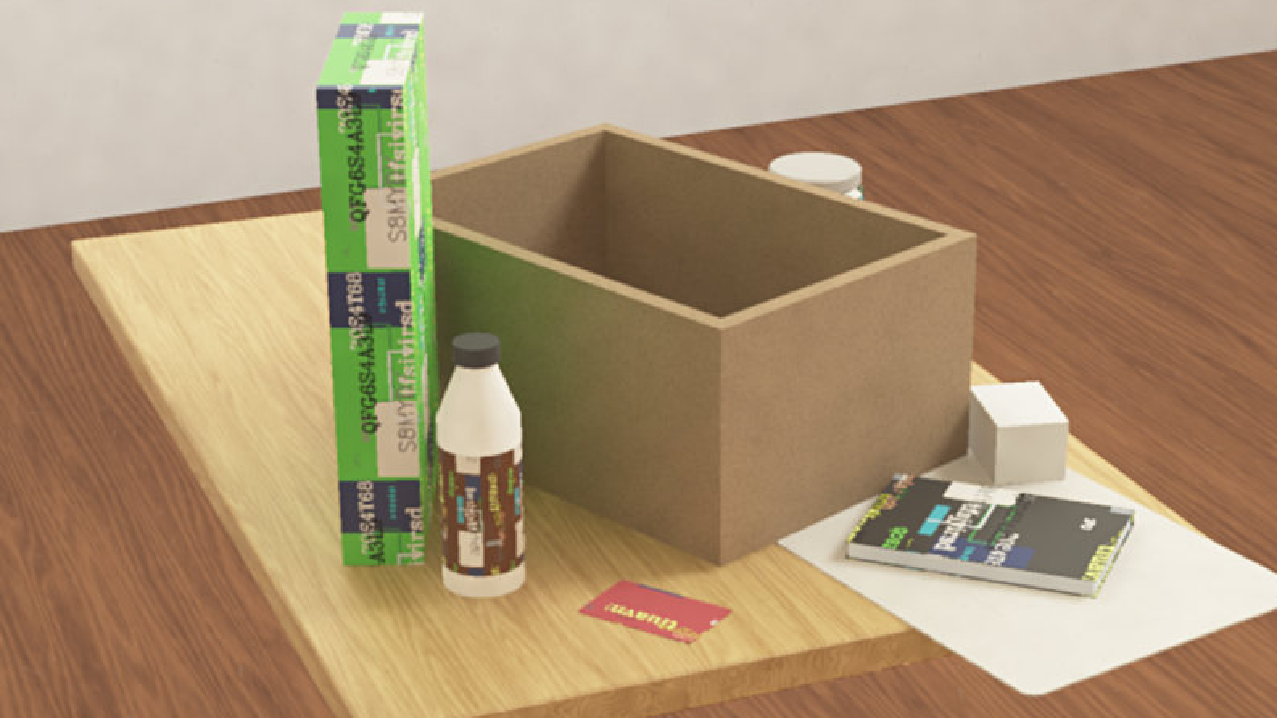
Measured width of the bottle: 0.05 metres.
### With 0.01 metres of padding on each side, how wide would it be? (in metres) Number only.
0.07

